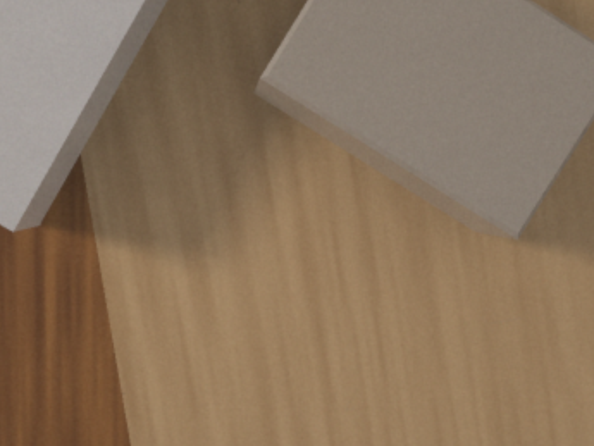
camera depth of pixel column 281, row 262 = 8.6in.
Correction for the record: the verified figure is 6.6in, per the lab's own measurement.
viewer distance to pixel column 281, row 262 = 6.6in.
